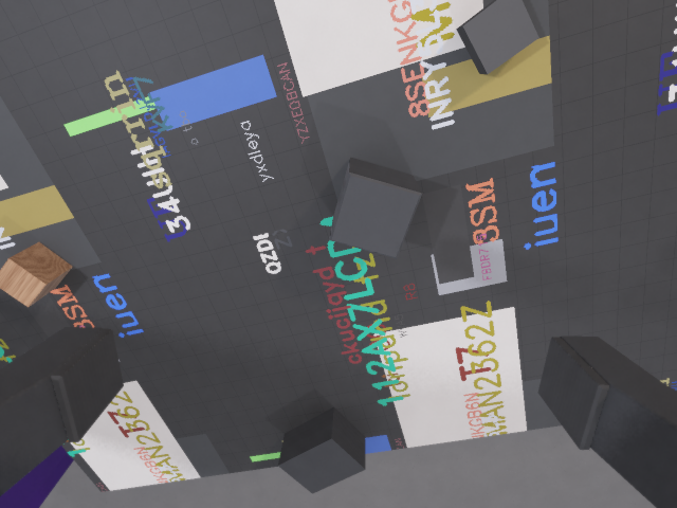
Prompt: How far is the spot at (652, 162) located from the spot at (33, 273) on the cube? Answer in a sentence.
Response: The spot at (33, 273) on the cube and the spot at (652, 162) are 389 millimetres apart.

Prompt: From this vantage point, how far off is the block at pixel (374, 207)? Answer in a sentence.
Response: The block at pixel (374, 207) is at a depth of 201 millimetres.

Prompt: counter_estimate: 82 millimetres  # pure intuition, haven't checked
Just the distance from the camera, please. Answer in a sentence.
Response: Seen from the camera, the block at pixel (374, 207) lies at a depth of 201 millimetres.

